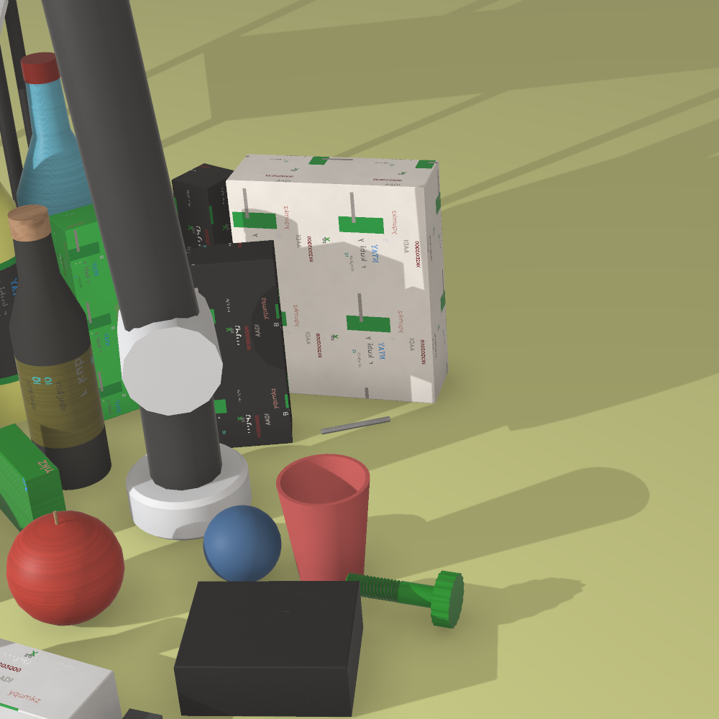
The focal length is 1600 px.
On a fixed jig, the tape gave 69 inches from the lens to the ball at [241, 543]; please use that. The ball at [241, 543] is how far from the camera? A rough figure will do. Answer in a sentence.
In camera coordinates, the ball at [241, 543] has a depth of 69 inches.
